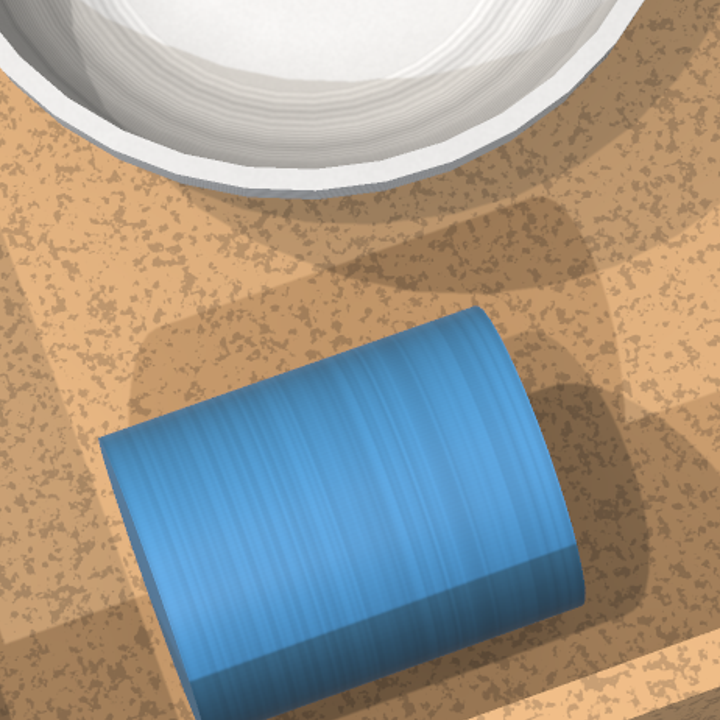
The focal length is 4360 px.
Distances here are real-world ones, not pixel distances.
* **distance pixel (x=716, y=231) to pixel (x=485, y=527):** 7.4 cm
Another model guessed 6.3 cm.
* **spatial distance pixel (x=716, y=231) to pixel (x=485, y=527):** 7.4 cm
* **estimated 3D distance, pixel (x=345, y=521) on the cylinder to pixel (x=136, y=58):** 9 cm
